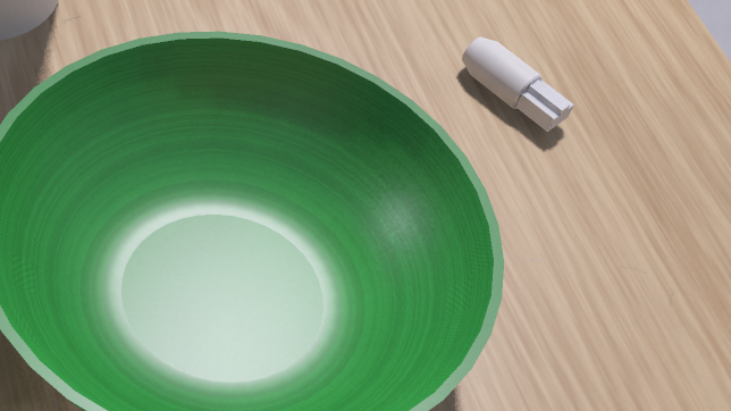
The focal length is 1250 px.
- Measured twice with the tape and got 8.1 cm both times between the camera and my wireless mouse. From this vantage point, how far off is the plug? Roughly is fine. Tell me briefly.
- The depth is 44 cm.
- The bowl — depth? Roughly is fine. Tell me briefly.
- 39 cm, roughly.
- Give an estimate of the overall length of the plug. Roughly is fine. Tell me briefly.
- About 4 cm.
